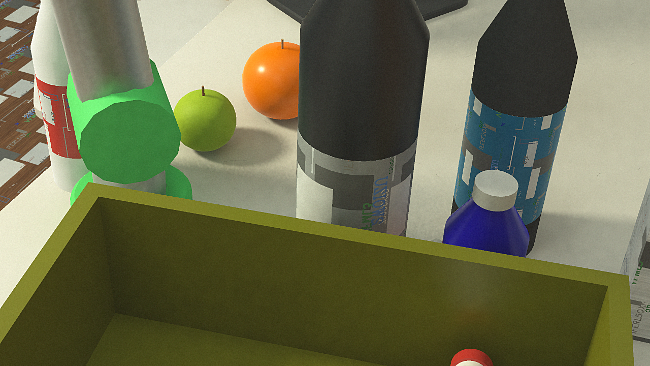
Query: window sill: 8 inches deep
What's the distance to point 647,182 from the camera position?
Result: 35.1 inches.
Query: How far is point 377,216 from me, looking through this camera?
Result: 26.6 inches.
